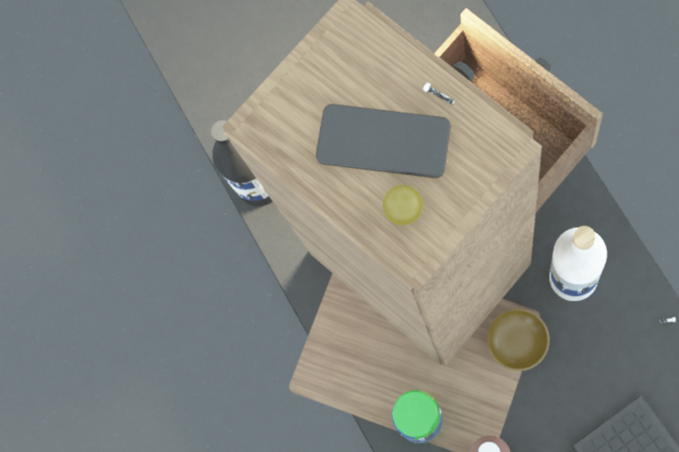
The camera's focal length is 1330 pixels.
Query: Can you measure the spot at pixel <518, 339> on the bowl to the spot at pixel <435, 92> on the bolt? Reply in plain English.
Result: approx 0.71 m
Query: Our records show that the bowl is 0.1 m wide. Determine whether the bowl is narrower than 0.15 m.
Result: yes
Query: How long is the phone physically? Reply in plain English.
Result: It's 0.15 m long.
